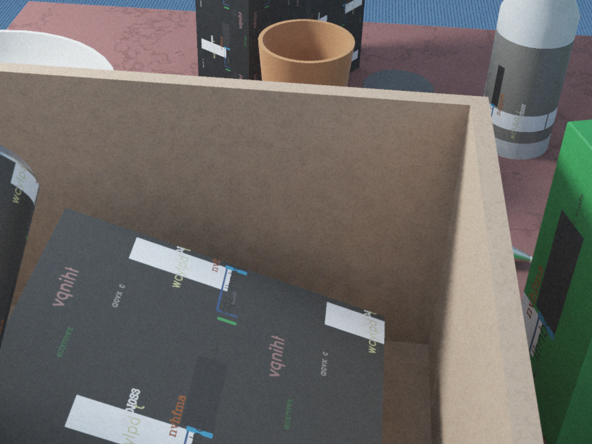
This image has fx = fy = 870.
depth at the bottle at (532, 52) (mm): 638
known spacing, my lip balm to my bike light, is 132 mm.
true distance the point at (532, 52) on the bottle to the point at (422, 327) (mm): 242
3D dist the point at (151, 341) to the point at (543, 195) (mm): 375
